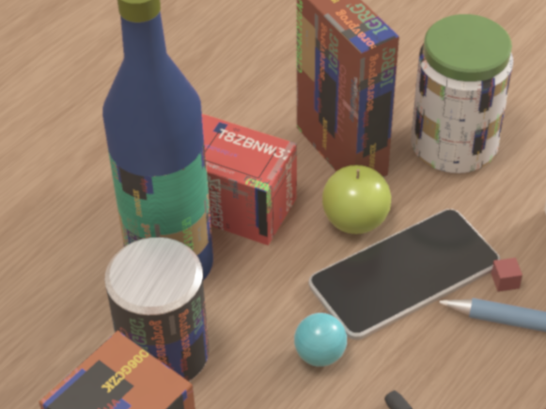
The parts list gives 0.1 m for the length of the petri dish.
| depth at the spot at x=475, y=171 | 1.16 m |
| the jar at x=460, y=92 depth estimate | 1.08 m |
